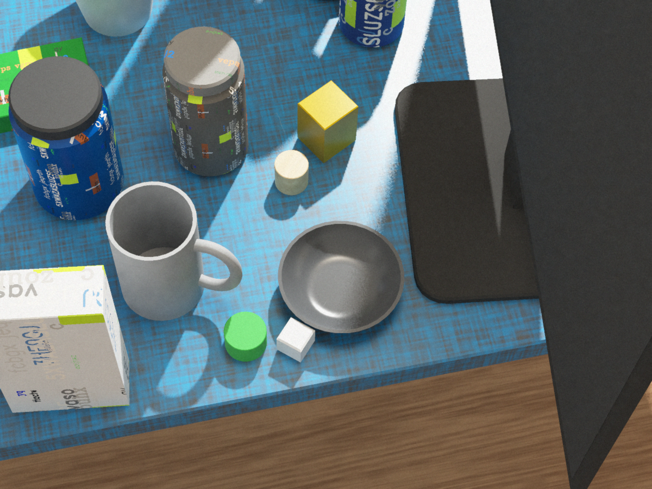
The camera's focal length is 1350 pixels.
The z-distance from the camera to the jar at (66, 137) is 1037 millimeters.
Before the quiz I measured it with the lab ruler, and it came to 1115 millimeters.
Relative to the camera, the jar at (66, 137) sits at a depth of 1115 millimeters.
